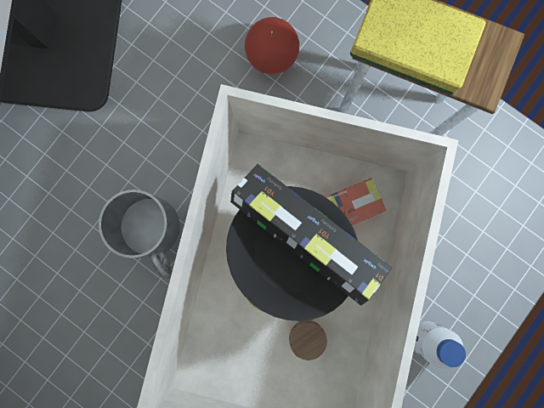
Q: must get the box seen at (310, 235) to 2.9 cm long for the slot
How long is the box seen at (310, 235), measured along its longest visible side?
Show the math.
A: Distance from the camera ≈ 53.5 cm
Opposite edges: (240, 181), (377, 287)
Span in the image = √((377 - 240)² + (287 - 181)²) = 173 px
Focal length ≈ 500 px
Actual span = distance from the camera × span in the image / focal length = 53.5 × 173 / 500 = 18.5 cm
